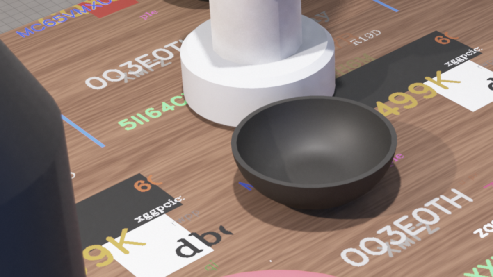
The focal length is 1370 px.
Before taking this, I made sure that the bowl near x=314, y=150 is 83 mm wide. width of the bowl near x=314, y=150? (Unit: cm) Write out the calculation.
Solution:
Actual span ≈ 8.3 cm (as stated)
Answer: 8.3 cm
